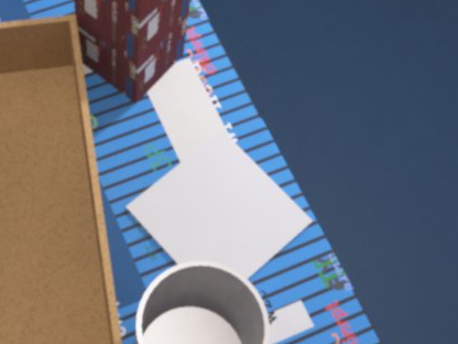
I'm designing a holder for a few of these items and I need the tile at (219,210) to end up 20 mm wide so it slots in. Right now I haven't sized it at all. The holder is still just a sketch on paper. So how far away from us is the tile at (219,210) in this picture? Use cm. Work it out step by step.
Real span ≈ 10.8 cm
Opposite edges: (171, 257), (264, 173)
Apparent span = sqrt((264 - 171)^2 + (257 - 173)^2) = 125 px
Focal length ≈ 900 px
Distance from the camera = focal length * real span / apparent span = 900 * 10.8 / 125 = 77.8 cm
